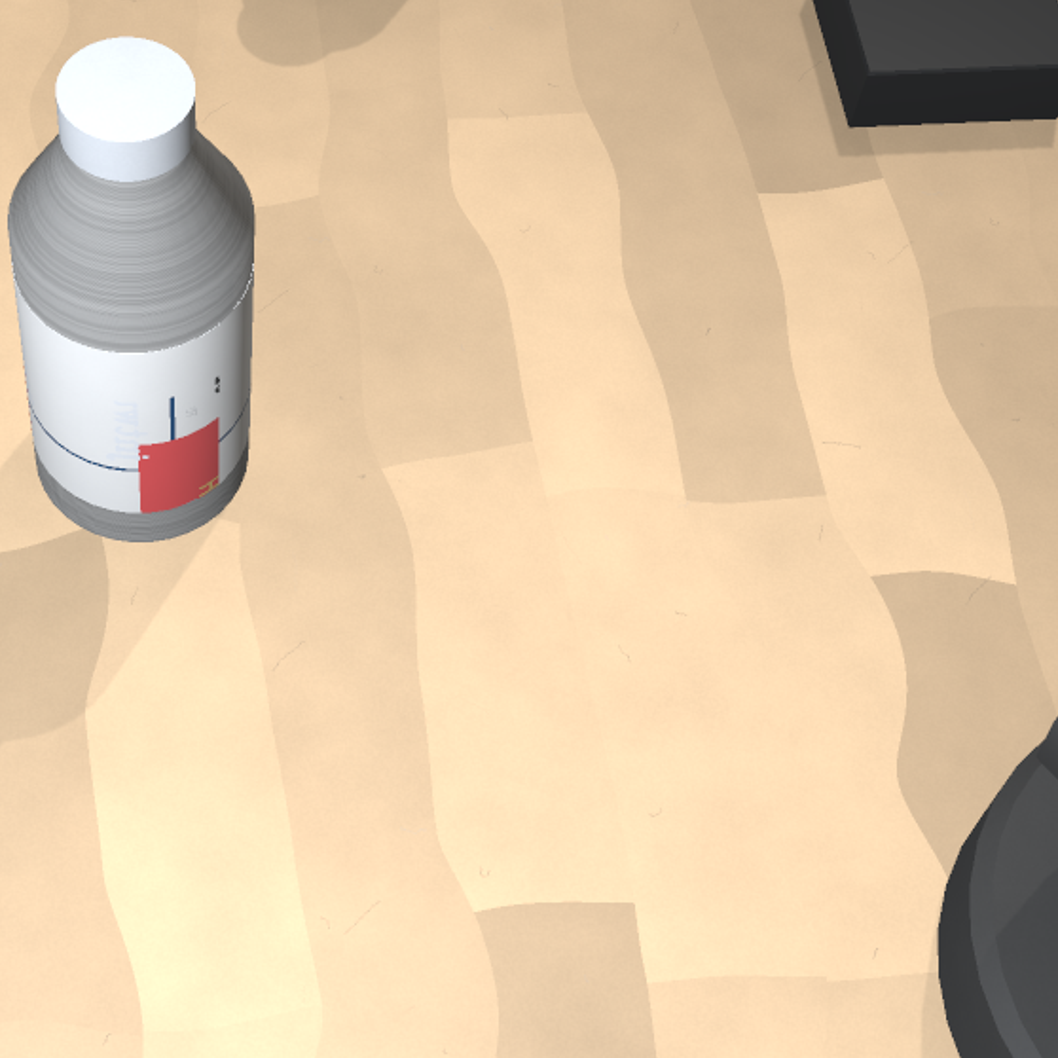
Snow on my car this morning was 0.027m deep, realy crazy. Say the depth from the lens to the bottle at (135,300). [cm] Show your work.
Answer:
Actual size: about 5.4 cm
Edges: (16, 290), (253, 290)
Apparent size = 253 - 16 = 237 px
Focal length: about 2260 px
Depth = focal length * actual size / apparent size = 2260 * 5.4 / 237 = 51.5 cm
